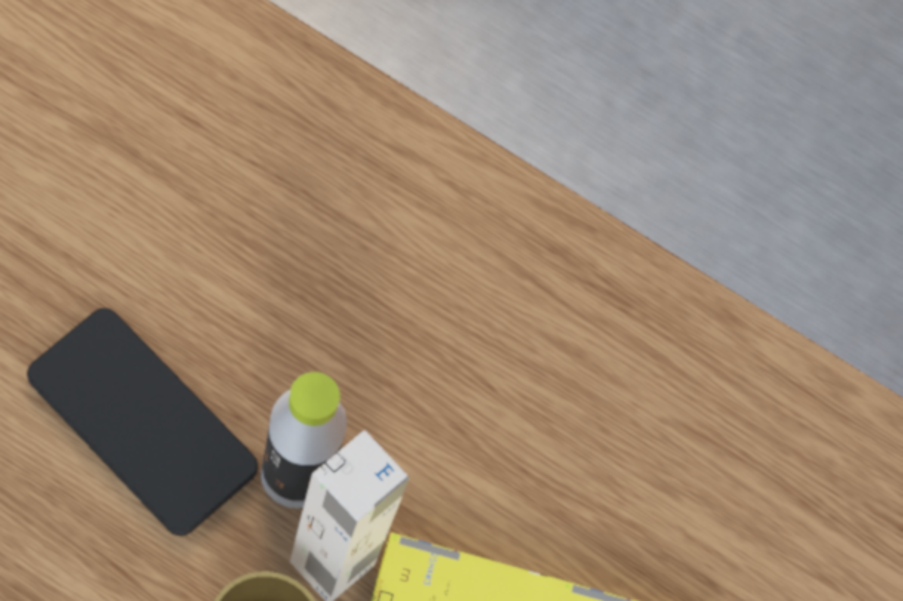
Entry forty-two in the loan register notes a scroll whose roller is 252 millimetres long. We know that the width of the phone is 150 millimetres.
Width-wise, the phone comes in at 150 millimetres.
